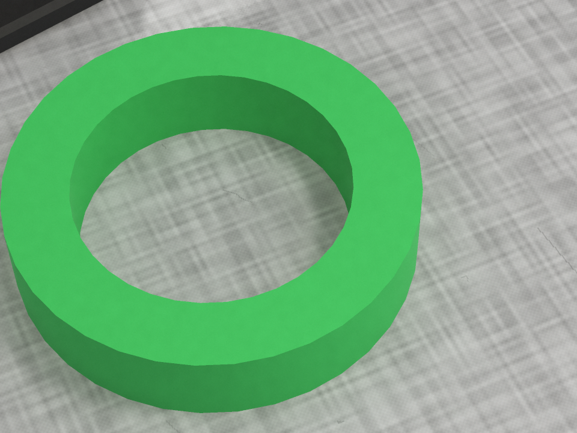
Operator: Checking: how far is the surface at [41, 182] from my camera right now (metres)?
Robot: About 0.441m.
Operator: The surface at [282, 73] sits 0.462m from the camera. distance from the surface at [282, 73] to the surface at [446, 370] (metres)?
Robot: Straight line: 0.096m.
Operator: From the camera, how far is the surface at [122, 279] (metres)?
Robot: 0.451m.
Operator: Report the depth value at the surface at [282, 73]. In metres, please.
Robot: 0.462m from the camera.
